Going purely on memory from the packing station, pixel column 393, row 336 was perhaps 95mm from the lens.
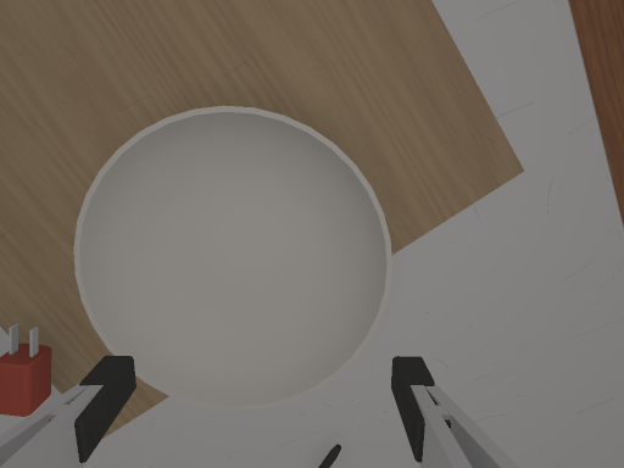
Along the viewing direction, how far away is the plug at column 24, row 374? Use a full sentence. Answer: Relative to the camera, the plug at column 24, row 374 sits at a depth of 257mm.
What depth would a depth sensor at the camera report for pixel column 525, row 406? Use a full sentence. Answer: The camera sees pixel column 525, row 406 at a depth of 301mm.
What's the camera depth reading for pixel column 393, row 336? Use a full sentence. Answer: Relative to the camera, pixel column 393, row 336 sits at a depth of 287mm.
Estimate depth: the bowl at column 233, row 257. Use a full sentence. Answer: The z-distance from the camera to the bowl at column 233, row 257 is 268mm.
